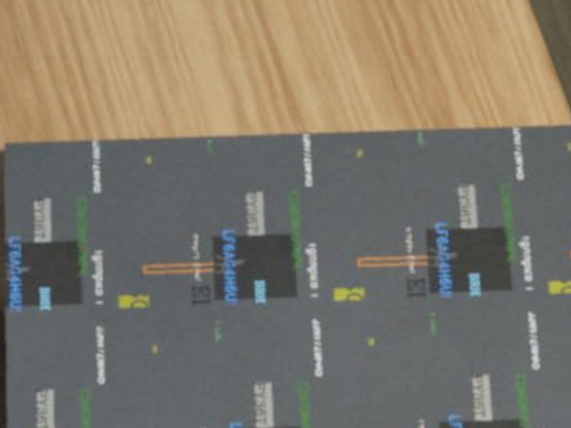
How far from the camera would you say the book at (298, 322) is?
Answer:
1.29 meters
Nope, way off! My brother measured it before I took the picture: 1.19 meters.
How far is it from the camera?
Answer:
1.19 meters
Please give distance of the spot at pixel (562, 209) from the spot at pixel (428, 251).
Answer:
0.05 meters
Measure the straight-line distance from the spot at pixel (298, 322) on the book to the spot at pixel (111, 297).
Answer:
0.06 meters
